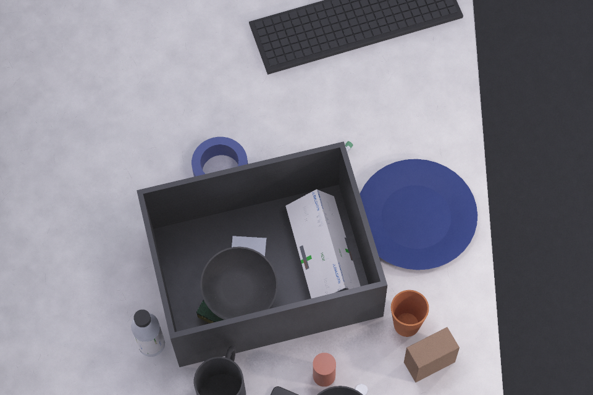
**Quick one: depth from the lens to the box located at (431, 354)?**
approximately 243 cm

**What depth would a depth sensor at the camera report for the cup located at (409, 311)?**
approximately 255 cm

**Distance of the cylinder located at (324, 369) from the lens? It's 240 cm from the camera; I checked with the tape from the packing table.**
240 cm

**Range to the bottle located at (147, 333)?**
approximately 239 cm

